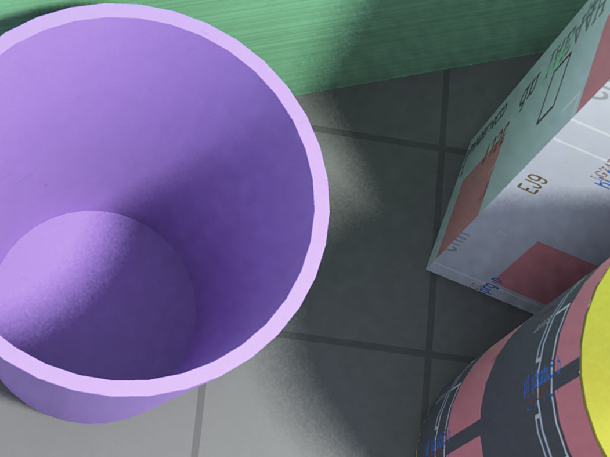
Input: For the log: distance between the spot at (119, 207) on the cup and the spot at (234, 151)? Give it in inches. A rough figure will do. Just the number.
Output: 2
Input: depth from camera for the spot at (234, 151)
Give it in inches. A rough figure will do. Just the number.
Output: 13
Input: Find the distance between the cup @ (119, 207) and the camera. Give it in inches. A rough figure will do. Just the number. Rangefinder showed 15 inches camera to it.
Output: 15
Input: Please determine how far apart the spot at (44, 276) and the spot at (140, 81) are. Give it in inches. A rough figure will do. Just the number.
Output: 3
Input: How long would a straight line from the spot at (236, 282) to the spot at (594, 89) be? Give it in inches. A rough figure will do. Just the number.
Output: 4
